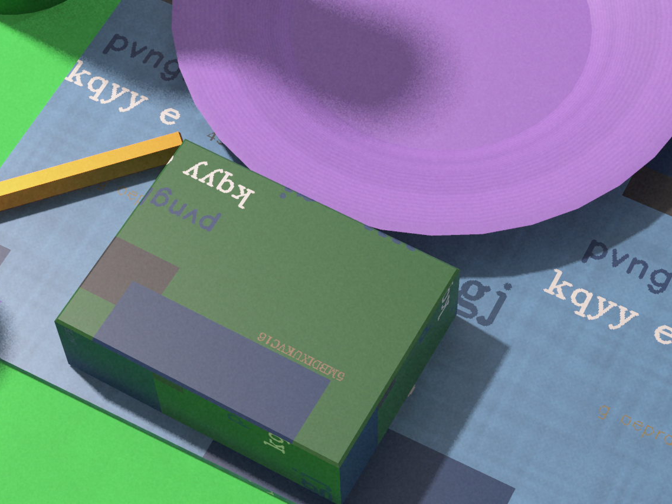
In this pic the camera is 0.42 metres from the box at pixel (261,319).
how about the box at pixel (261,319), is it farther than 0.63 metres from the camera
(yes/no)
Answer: No.
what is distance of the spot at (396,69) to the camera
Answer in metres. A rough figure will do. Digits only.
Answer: 0.48
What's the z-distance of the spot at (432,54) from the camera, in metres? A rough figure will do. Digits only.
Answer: 0.48
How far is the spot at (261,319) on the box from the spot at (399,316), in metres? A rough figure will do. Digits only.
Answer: 0.03
